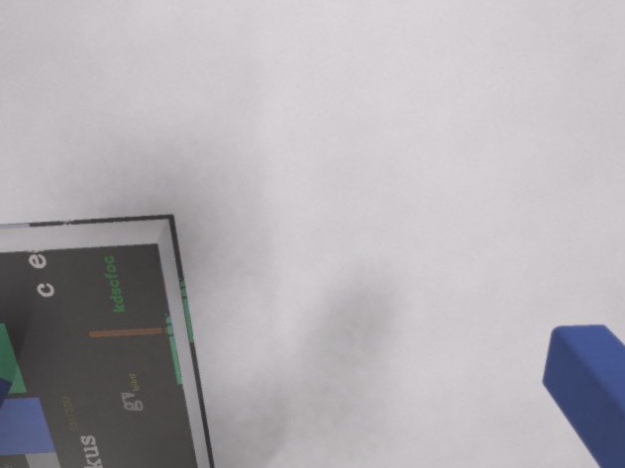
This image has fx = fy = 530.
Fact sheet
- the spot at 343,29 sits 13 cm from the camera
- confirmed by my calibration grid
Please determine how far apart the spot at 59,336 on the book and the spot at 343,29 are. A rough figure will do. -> Roughly 11 cm.
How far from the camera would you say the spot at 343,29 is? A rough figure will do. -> 13 cm.
